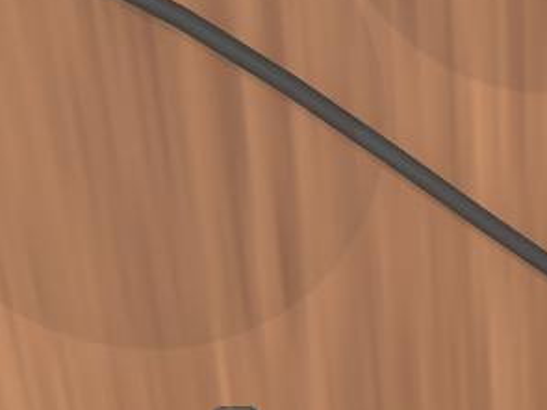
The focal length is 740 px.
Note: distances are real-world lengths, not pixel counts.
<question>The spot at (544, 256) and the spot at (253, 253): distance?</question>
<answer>6.3 centimetres.</answer>
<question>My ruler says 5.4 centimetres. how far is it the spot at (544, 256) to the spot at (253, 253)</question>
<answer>5.4 centimetres.</answer>
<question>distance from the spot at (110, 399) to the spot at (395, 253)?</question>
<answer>6.2 centimetres.</answer>
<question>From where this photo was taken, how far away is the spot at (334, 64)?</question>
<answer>13 centimetres.</answer>
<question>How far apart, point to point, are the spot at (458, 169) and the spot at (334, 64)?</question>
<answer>2.9 centimetres.</answer>
